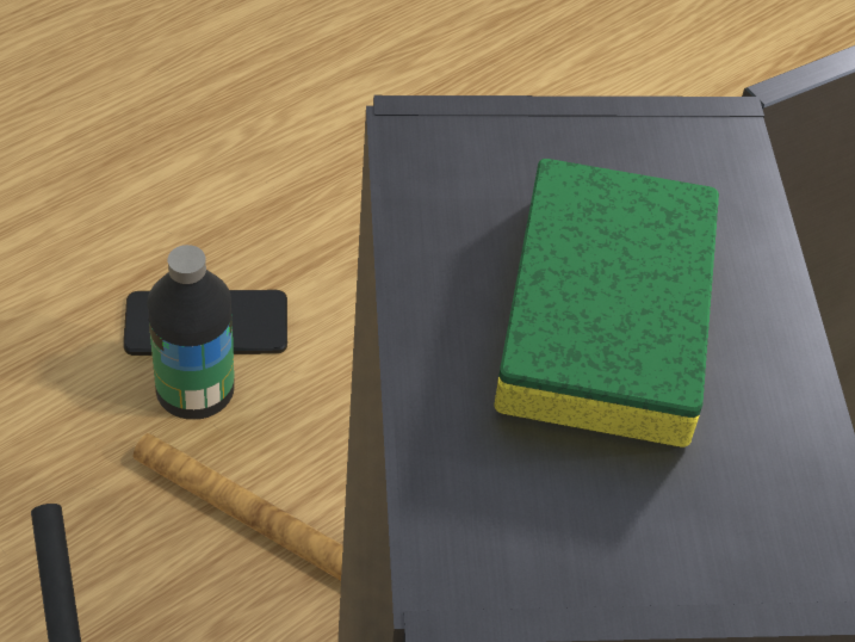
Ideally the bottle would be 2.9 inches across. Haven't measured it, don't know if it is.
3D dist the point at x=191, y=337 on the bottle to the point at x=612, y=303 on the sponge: 29.9 inches.
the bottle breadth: 2.6 inches.
